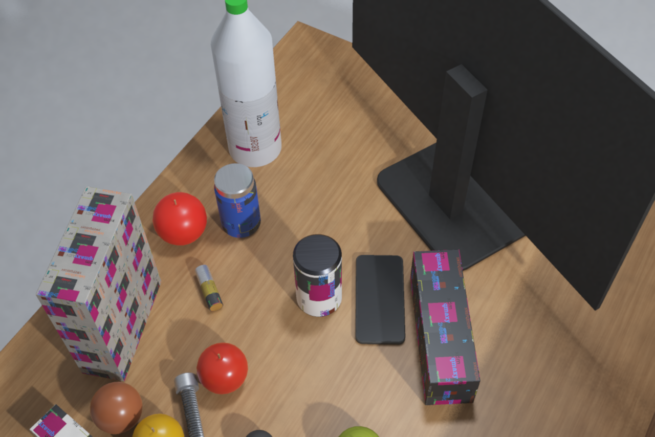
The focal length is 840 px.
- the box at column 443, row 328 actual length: 21 centimetres
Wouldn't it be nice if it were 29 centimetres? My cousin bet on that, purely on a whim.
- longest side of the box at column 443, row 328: 21 centimetres
